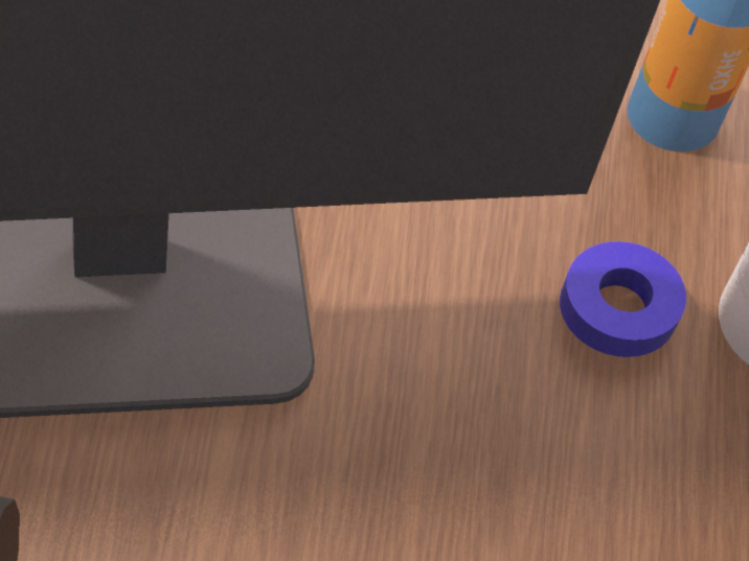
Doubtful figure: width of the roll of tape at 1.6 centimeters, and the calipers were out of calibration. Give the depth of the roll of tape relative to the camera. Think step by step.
True span: about 7.0 cm
Endpoints: (568, 272), (676, 326)
Span in the image = sqrt((676 - 568)^2 + (326 - 272)^2) = 121 px
Focal length: about 1790 px
Depth = focal length * true span / span in the image = 1790 * 7.0 / 121 = 103.6 cm
